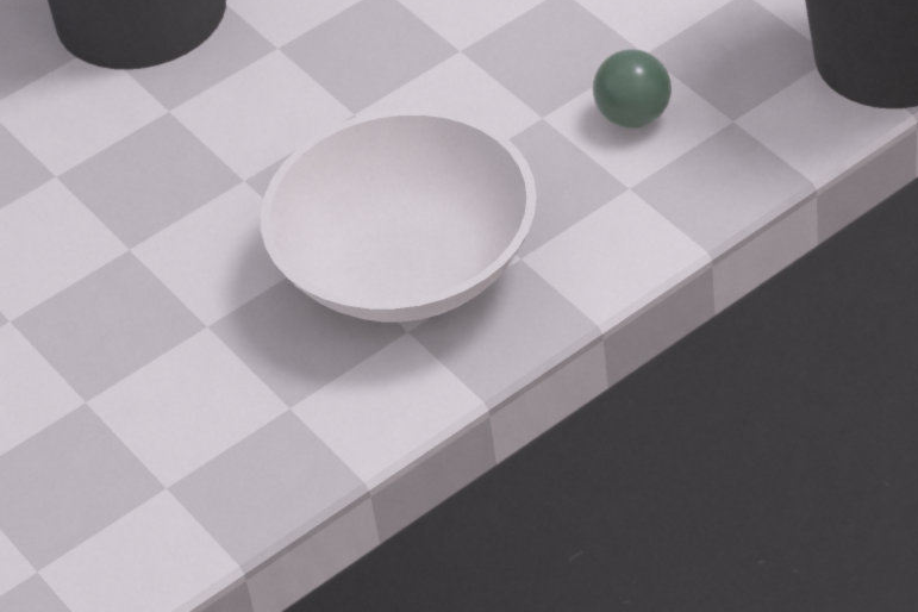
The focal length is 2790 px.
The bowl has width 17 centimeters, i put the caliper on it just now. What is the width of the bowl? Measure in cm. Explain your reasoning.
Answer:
Actual size = 17.0 cm (from the question)
There's nothing to calculate: the width is 17.0 cm.
